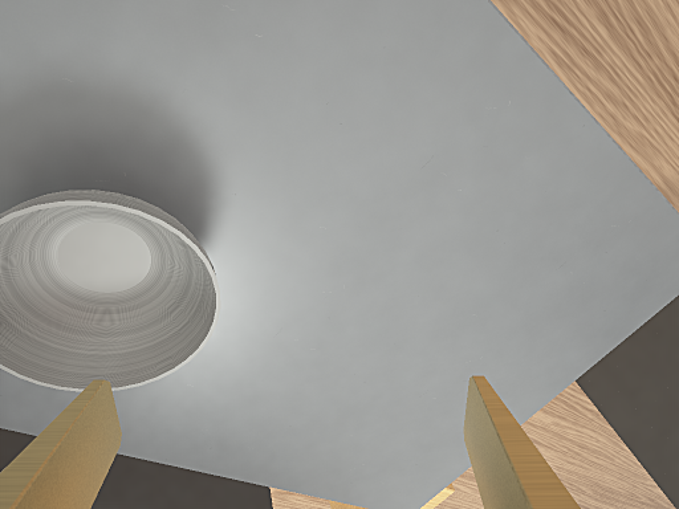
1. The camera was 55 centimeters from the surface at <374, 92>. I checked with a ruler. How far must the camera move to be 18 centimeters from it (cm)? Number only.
37
